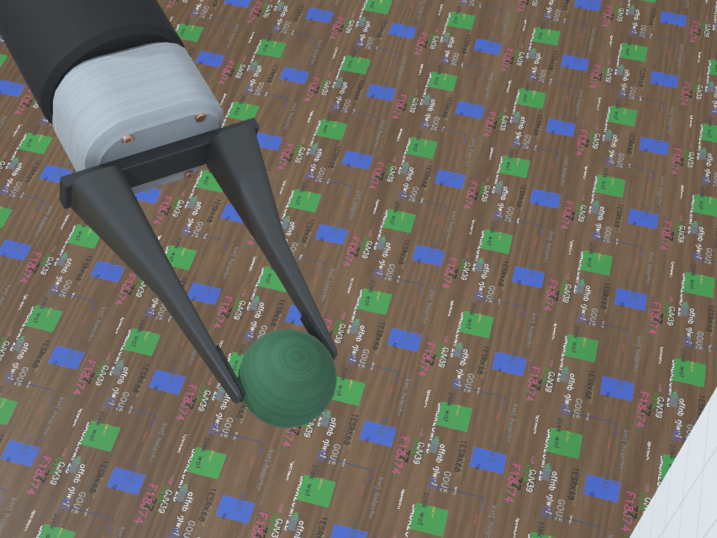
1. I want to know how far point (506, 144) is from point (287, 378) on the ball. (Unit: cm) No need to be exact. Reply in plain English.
It comes to 145 cm.
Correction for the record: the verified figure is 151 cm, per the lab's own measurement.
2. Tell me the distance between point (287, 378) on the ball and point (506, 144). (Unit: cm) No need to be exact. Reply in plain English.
I get 151 cm.
